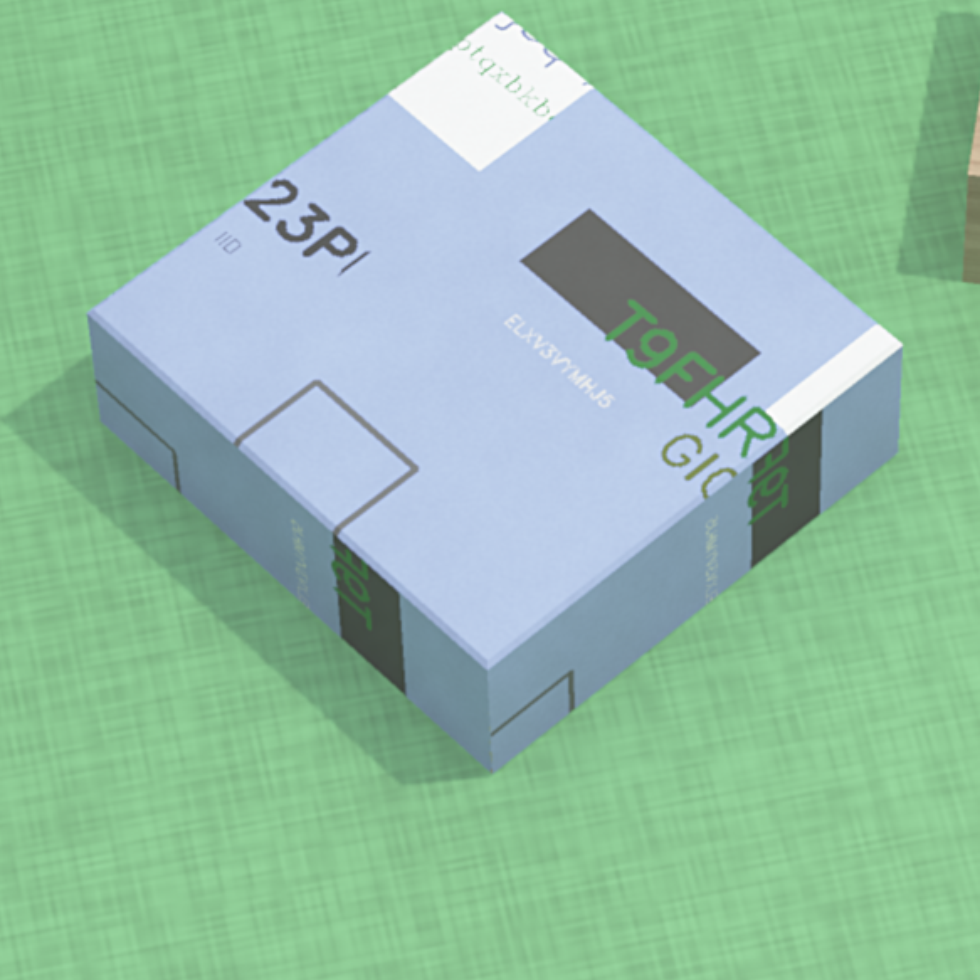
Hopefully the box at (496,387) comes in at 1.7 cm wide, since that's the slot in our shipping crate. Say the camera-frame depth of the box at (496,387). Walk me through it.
True span ≈ 9.1 cm
Edge pixels: (274, 178), (727, 586)
Span in the image = sqrt((727 - 274)^2 + (586 - 178)^2) = 610 px
Focal length ≈ 6520 px
Distance from the camera = focal length * true span / span in the image = 6520 * 9.1 / 610 = 97.3 cm
